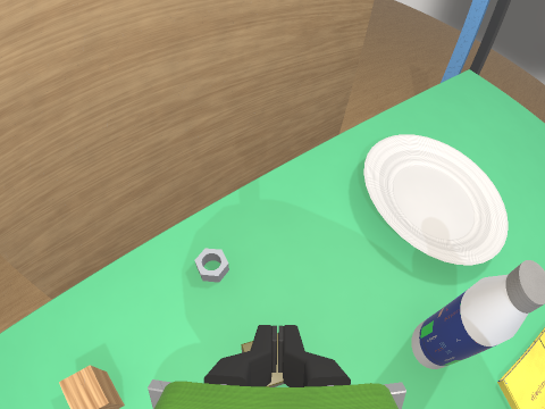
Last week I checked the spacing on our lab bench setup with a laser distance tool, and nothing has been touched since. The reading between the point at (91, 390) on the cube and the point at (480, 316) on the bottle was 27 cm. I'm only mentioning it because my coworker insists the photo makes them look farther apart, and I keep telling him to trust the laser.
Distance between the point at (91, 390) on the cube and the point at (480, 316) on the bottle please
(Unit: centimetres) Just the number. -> 27
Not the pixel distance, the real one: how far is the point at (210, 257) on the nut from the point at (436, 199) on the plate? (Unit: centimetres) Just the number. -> 27
